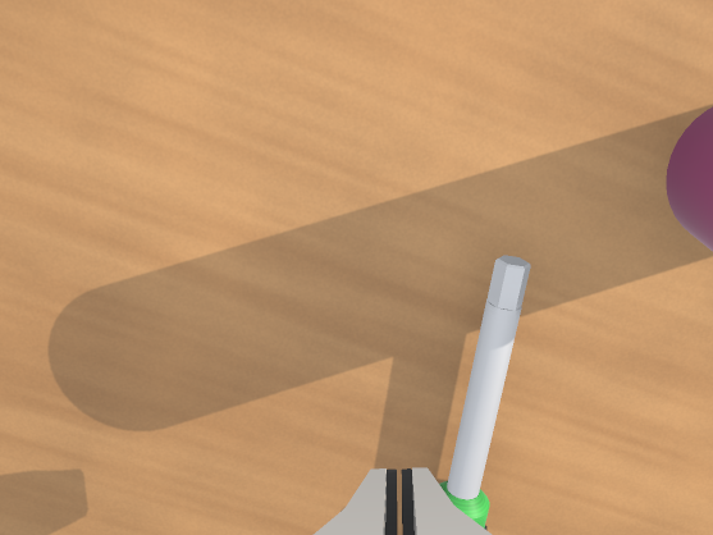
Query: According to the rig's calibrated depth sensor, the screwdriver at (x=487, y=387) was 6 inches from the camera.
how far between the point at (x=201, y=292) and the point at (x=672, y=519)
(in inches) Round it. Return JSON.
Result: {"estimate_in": 5}
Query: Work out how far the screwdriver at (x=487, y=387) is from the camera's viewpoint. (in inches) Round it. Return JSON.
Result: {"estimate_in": 6}
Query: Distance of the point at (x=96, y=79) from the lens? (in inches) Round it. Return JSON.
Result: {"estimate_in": 6}
